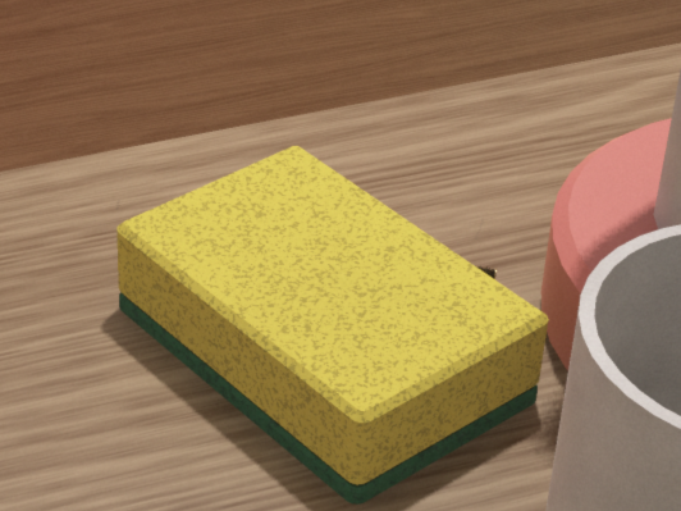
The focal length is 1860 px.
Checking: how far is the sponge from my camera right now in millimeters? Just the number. 485
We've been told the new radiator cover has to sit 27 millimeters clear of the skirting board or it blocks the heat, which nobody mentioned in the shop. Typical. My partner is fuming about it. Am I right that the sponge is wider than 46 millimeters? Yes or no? Yes.
